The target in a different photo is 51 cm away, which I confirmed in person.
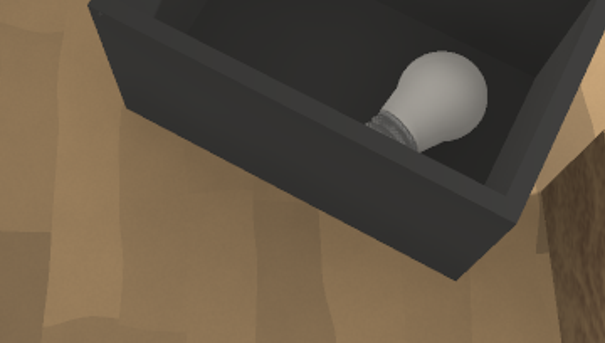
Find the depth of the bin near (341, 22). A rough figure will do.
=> ~26 cm
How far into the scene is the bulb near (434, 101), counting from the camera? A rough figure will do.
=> ~23 cm
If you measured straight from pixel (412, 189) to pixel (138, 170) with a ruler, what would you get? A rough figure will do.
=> ~8 cm
